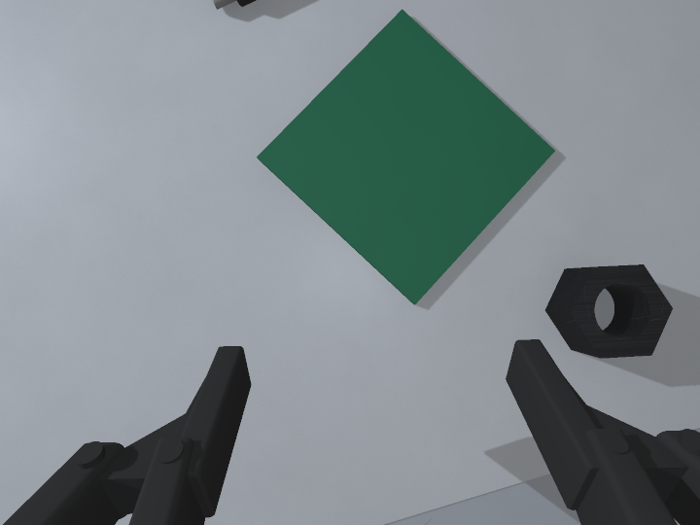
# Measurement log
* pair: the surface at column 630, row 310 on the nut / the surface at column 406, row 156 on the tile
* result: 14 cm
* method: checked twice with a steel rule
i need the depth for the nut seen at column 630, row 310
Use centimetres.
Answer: 19.3
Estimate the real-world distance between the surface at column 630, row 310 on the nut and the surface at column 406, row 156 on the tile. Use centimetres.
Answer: 14
